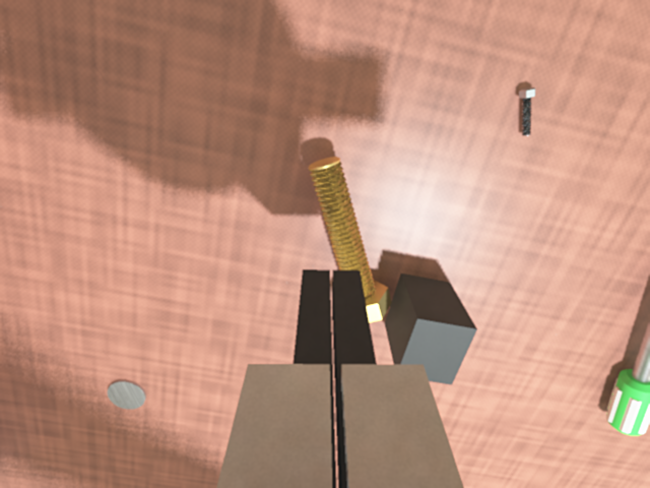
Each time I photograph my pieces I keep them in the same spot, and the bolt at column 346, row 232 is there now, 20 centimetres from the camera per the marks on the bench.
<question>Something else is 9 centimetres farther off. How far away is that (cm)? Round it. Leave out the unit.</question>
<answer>29</answer>
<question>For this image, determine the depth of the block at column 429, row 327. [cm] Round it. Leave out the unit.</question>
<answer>19</answer>
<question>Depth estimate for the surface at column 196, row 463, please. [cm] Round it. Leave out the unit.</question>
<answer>31</answer>
